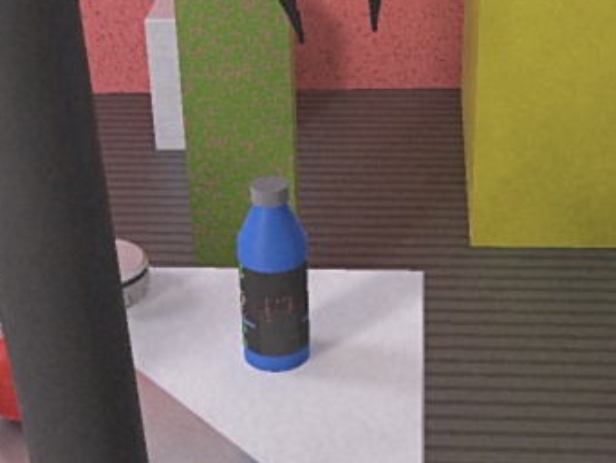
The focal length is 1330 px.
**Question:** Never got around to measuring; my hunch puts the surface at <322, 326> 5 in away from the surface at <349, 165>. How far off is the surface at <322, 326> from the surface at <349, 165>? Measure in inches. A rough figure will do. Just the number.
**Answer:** 78

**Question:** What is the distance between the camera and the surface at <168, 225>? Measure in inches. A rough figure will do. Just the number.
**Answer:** 113

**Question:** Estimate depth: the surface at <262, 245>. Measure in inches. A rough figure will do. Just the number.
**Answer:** 41

